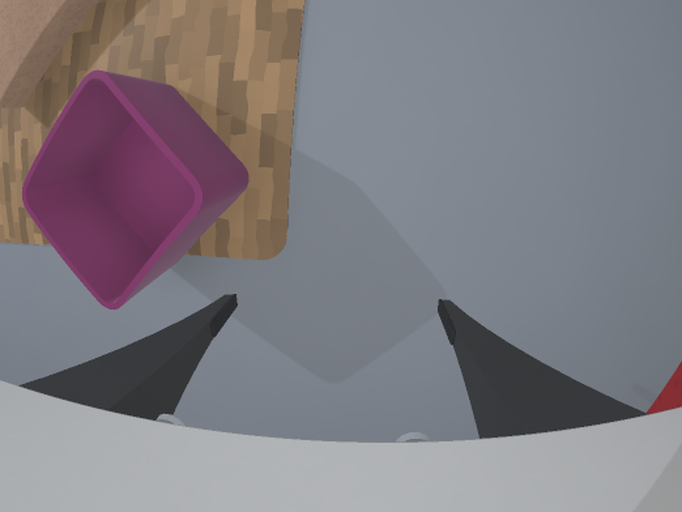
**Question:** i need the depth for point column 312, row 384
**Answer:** Its depth is about 28 centimetres.

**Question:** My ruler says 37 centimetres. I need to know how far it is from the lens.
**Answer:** It's 37 centimetres away.

